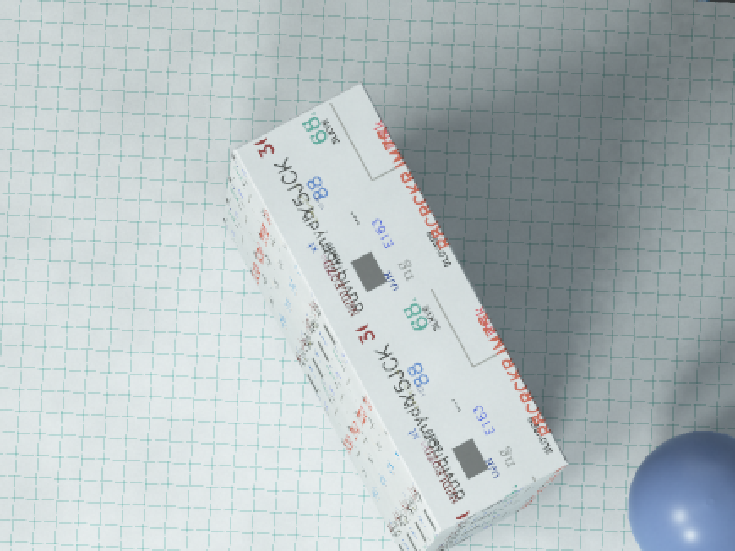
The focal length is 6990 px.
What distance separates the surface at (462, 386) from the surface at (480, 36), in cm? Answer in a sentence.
The segment joining the surface at (462, 386) and the surface at (480, 36) has a length of 35 cm.

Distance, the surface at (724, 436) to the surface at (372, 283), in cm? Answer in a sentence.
The surface at (724, 436) and the surface at (372, 283) are 30 cm apart.

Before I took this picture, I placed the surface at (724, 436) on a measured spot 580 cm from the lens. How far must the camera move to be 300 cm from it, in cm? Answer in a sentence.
That comes to 280 cm.

